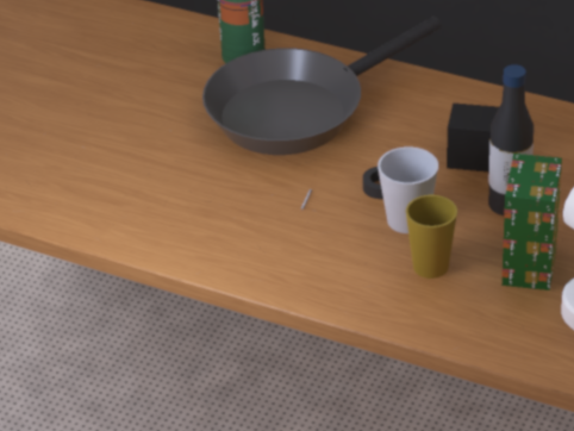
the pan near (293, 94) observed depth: 9.9 feet
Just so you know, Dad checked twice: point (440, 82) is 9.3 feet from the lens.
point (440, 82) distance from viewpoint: 9.3 feet
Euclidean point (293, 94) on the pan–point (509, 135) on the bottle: 1.4 feet
